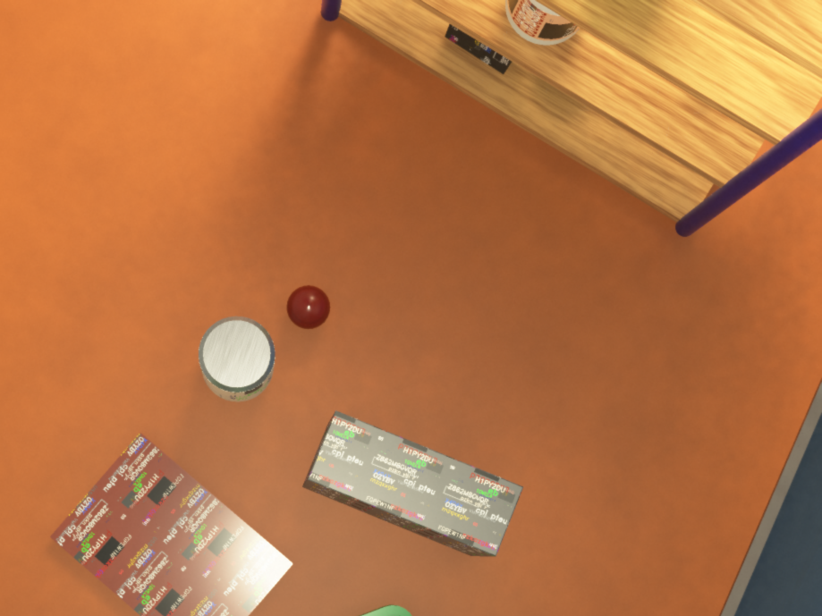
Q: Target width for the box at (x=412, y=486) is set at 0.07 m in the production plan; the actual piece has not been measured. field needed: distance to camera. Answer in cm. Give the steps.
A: Physical span ≈ 6.9 cm
Endpoints: (397, 525), (428, 448)
Span in pixels = √((428 - 397)² + (525 - 448)²) = 83 px
Focal length ≈ 2140 px
Distance from the camera = focal length × physical span / span in pixels = 2140 × 6.9 / 83 = 177.9 cm
